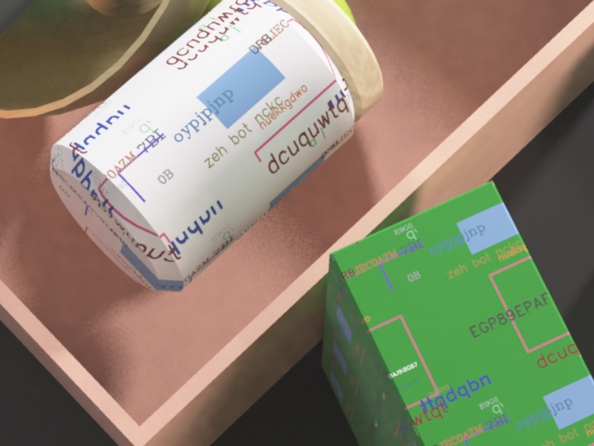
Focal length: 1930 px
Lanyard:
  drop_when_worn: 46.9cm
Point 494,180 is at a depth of 82.2cm.
